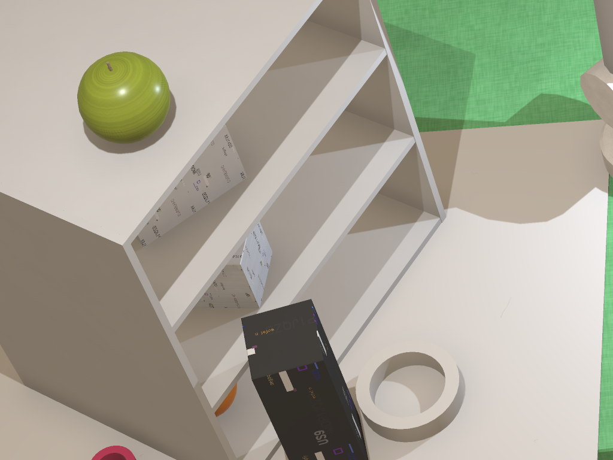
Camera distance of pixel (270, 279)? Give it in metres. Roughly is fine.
2.4
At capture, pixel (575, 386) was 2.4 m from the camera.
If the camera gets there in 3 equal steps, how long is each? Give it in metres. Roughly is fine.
0.8
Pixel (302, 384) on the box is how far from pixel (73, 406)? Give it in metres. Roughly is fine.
0.4
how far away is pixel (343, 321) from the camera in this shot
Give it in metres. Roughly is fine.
2.5
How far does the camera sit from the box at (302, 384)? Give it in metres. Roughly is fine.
2.3
